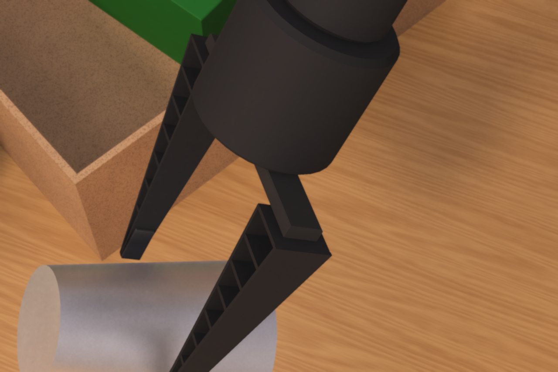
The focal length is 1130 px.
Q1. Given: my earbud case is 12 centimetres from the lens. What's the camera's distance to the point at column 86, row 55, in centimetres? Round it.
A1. 89 centimetres, roughly.

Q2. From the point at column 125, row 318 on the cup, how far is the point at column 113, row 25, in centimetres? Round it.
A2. I'd say 47 centimetres.

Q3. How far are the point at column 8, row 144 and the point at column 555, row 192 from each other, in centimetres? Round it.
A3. Around 40 centimetres, point to point.

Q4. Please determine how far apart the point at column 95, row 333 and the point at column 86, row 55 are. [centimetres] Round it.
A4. I get 46 centimetres.

